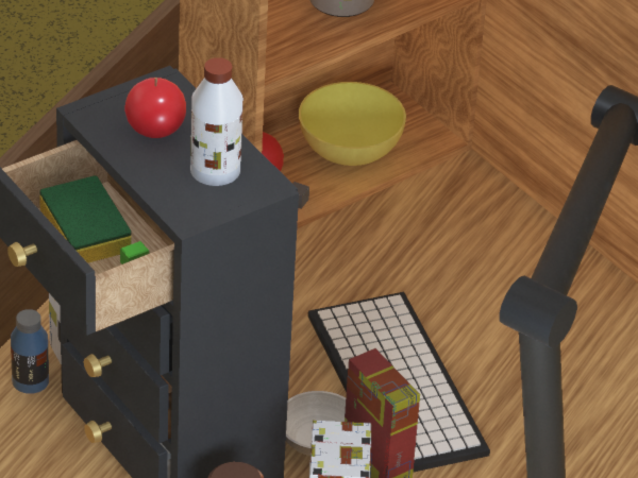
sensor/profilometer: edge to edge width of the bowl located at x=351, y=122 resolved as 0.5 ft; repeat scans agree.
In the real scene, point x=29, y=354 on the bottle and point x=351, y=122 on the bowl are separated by 2.4 ft, point to point.
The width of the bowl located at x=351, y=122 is 0.5 ft.
